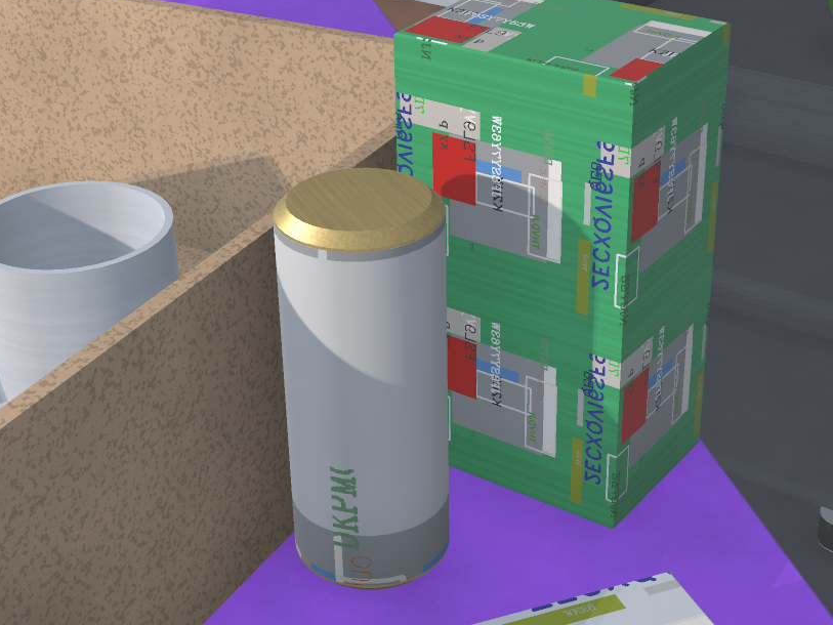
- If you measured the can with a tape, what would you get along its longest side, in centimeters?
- Roughly 13.9 centimeters.
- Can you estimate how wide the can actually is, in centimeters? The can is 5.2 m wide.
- I think there's been a mix-up: it looks like 5.2 centimeters, not 5.2 m.
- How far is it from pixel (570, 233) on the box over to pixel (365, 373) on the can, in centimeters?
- It comes to 8.4 centimeters.
